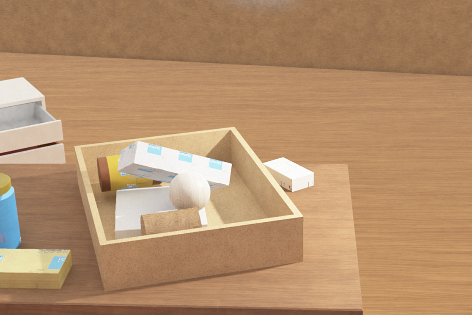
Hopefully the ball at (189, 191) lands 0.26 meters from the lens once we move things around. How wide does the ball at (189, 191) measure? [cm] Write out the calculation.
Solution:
Distance ≈ 139.6 cm
Endpoints: (168, 189), (209, 192)
Apparent span = √((209 - 168)² + (192 - 189)²) = 41 px
Focal length ≈ 890 px
True span = distance · apparent span / focal length = 139.6 · 41 / 890 = 6.4 cm
